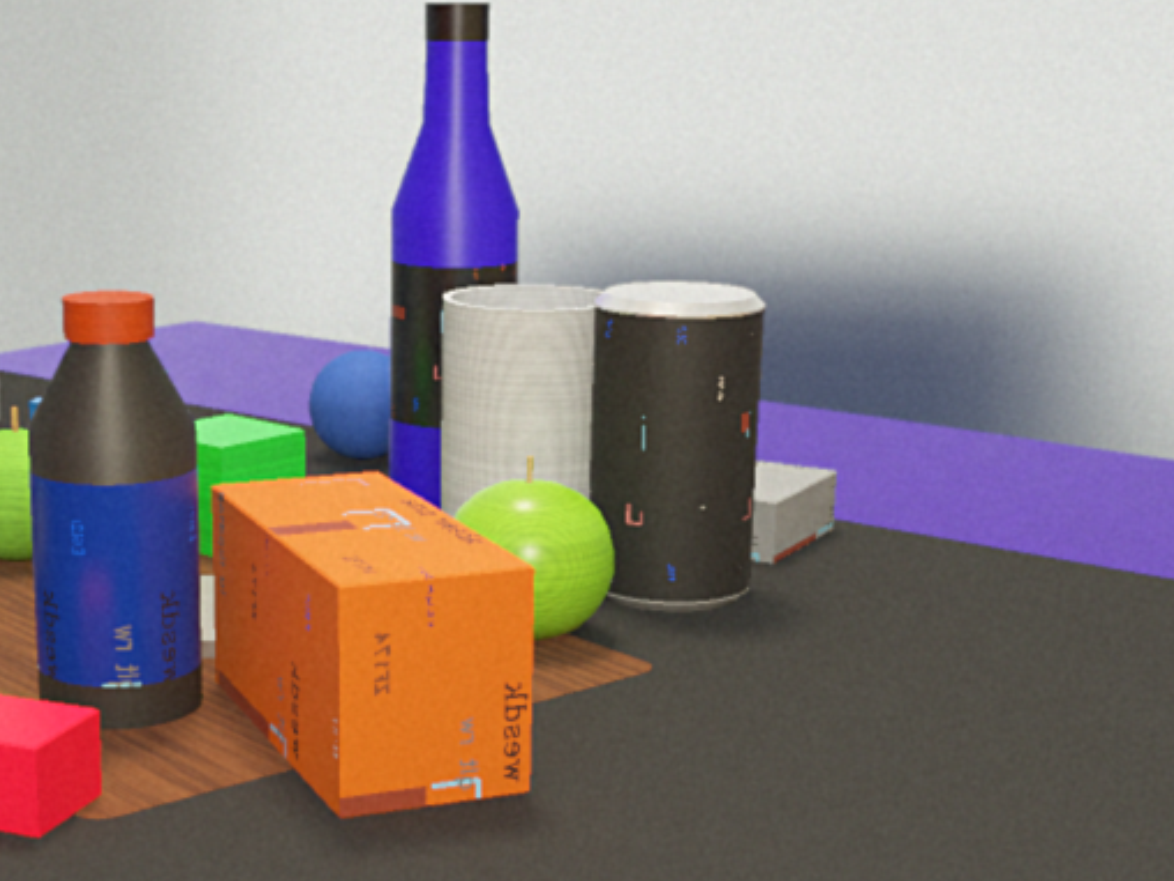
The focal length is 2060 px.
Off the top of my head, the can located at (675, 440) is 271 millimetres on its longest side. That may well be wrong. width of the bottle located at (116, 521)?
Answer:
54 millimetres.
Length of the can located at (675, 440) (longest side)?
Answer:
127 millimetres.
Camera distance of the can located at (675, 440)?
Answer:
793 millimetres.
